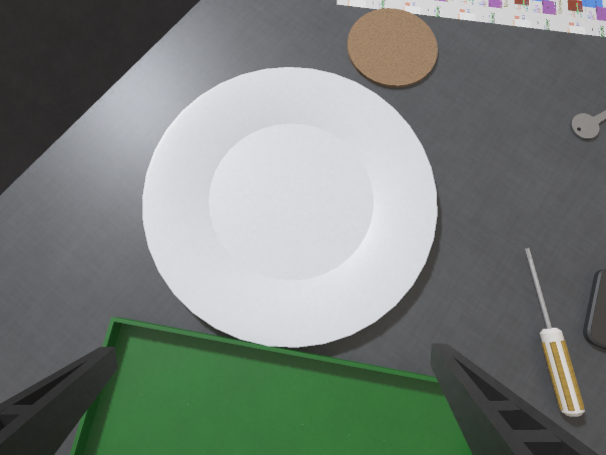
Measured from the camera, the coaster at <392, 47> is 15.7 inches away.
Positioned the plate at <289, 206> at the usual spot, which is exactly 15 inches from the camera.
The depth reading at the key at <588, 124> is 16.3 inches.
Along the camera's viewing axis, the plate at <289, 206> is 15 inches out.
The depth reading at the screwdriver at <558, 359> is 13.3 inches.
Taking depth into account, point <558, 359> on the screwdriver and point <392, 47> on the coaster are 13.8 inches apart.
